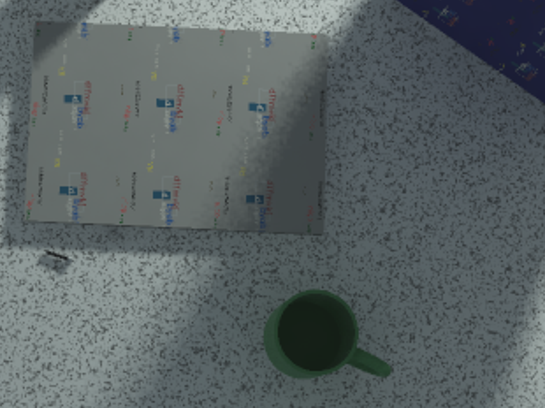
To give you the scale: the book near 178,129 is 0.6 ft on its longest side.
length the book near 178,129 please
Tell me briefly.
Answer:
0.6 ft end to end.
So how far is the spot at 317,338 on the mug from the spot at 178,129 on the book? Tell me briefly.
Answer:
0.5 ft
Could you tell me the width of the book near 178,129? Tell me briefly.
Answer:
0.4 ft wide.
